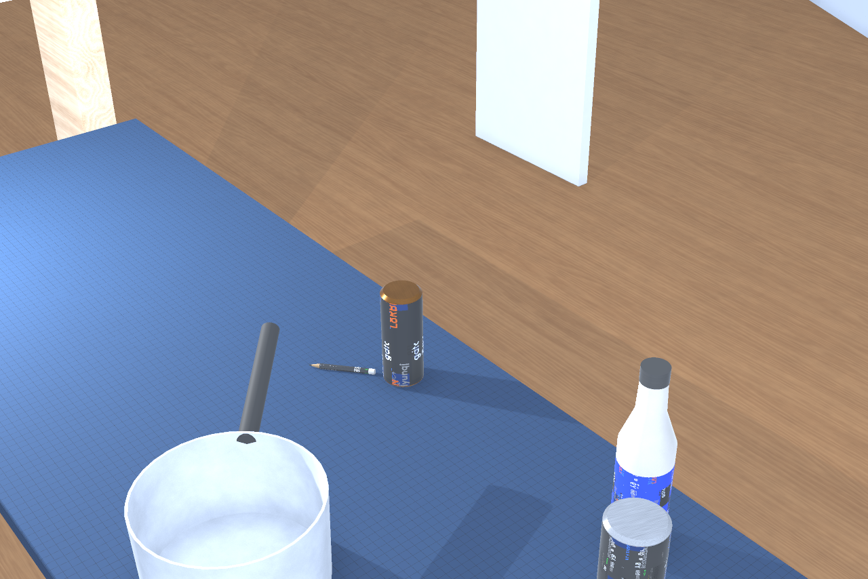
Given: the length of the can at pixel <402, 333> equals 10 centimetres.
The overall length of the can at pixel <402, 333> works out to 10 centimetres.
